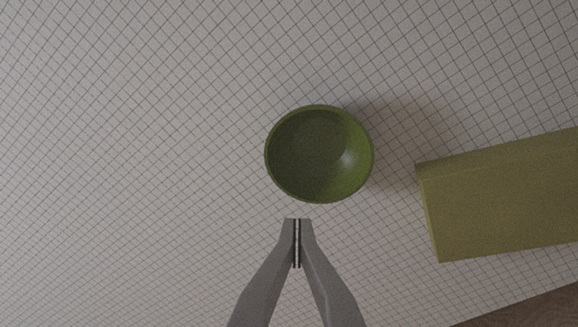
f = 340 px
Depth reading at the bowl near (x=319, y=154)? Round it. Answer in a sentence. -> The bowl near (x=319, y=154) sits about 13 inches away.
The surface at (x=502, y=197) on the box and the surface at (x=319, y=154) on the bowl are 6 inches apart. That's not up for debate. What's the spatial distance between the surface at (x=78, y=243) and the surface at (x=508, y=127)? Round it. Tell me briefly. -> Straight line: 18 inches.
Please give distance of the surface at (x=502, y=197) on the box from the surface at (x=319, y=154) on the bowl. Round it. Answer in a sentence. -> I get 6 inches.
